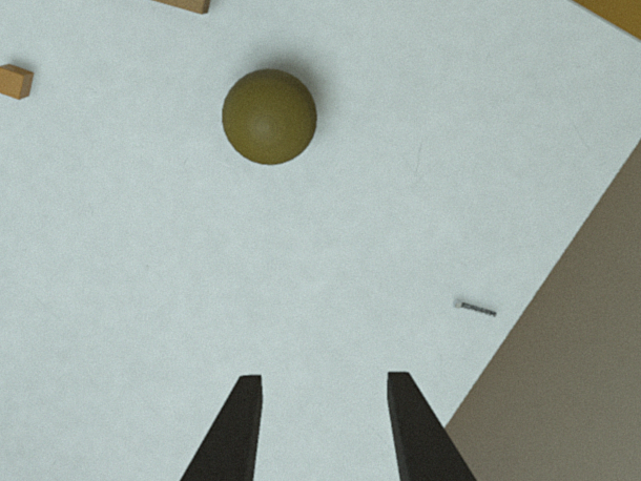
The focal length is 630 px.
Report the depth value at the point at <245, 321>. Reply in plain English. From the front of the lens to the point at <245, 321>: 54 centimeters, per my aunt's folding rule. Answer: It's 54 centimeters away.
